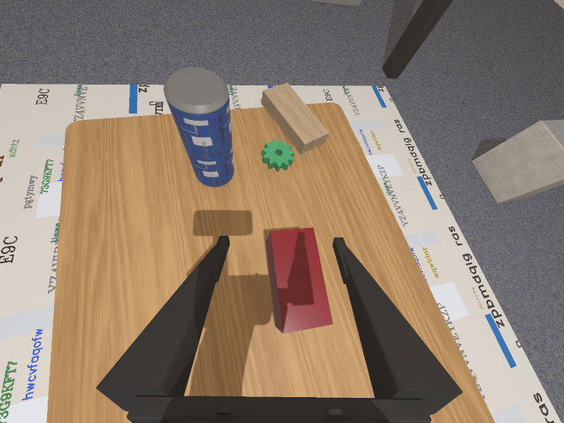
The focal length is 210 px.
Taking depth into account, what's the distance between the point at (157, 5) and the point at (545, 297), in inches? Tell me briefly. 109.7 inches or so.
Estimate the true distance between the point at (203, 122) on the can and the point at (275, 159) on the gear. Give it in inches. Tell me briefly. Just about 5.5 inches.
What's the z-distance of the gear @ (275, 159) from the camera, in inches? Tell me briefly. I'd estimate 12.1 inches.
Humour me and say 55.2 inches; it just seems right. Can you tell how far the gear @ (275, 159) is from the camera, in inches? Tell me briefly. About 12.1 inches.
